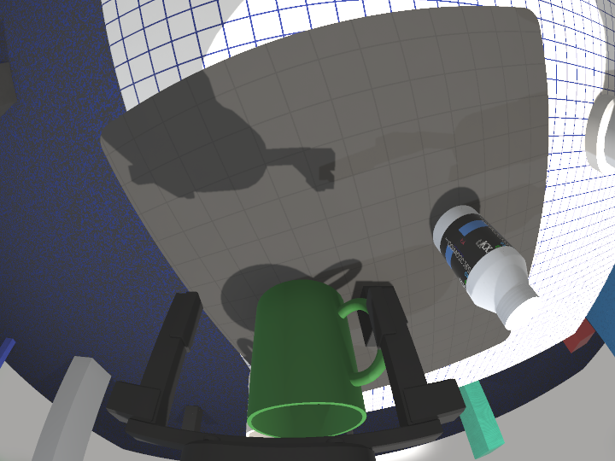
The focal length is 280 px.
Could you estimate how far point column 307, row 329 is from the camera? about 19.5 cm
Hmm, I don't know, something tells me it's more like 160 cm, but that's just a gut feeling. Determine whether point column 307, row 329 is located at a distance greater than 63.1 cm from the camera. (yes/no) no
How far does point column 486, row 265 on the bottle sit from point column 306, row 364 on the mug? about 13.5 cm
